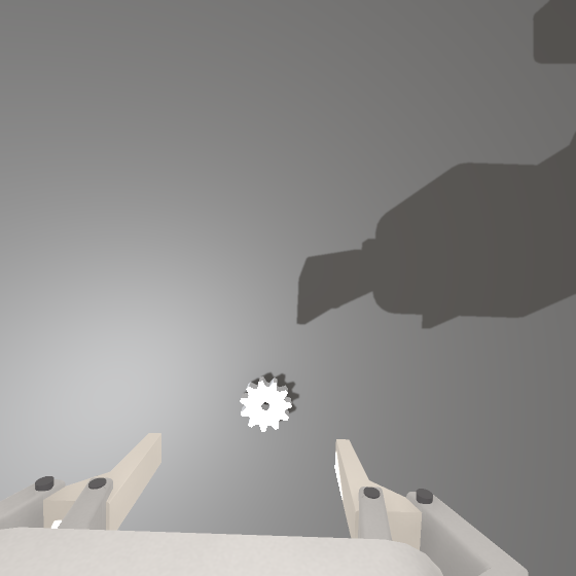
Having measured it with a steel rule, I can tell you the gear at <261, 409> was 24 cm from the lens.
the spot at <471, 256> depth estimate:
24.3 cm
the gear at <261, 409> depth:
24 cm
